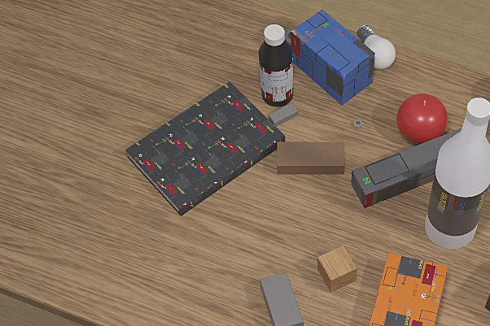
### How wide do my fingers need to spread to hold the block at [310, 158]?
0.05m

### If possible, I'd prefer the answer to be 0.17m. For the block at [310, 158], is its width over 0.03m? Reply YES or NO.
YES

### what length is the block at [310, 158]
0.1m

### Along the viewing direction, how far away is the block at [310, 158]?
1.48m

